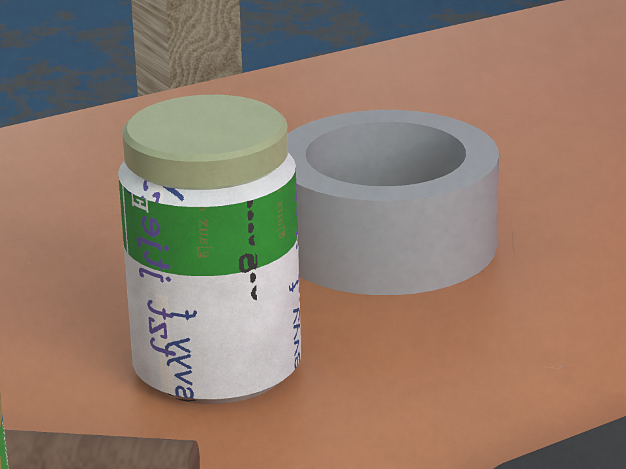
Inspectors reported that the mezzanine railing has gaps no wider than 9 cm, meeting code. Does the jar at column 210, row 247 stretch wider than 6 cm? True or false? true
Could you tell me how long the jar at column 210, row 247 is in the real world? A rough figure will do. about 13 cm
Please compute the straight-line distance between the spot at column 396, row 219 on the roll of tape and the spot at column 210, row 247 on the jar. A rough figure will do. about 13 cm
